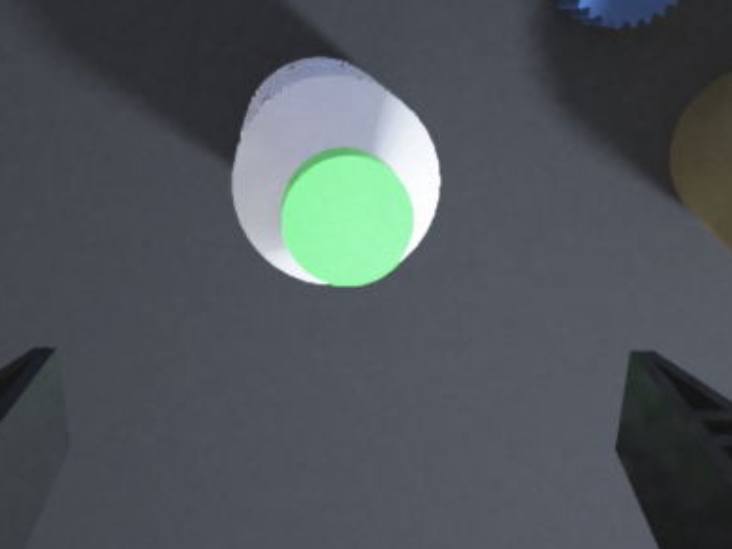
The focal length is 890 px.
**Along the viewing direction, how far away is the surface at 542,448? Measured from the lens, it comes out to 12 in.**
12 in.

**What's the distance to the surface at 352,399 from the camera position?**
11.5 in.

